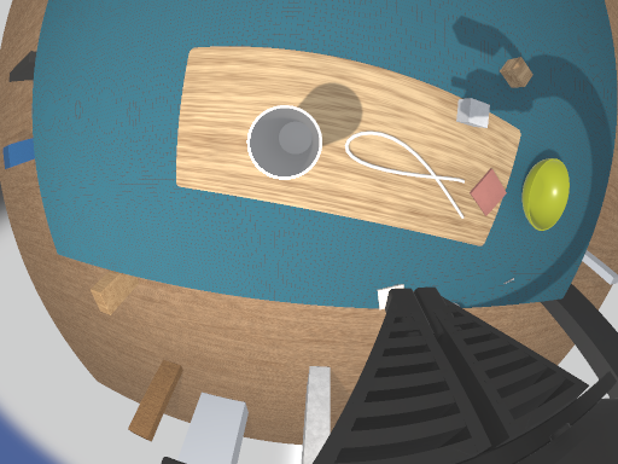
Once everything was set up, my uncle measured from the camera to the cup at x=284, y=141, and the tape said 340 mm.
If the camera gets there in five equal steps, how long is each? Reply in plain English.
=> That would be 68 mm.
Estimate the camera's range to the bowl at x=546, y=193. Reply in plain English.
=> The distance between the lens and the bowl at x=546, y=193 is 334 mm.
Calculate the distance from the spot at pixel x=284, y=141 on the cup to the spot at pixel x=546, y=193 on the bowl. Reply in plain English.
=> From the spot at pixel x=284, y=141 on the cup to the spot at pixel x=546, y=193 on the bowl it is 544 mm.
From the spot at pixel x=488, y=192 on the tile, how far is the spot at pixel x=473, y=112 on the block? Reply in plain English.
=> Measured point to point, the spot at pixel x=488, y=192 on the tile and the spot at pixel x=473, y=112 on the block are 153 mm apart.
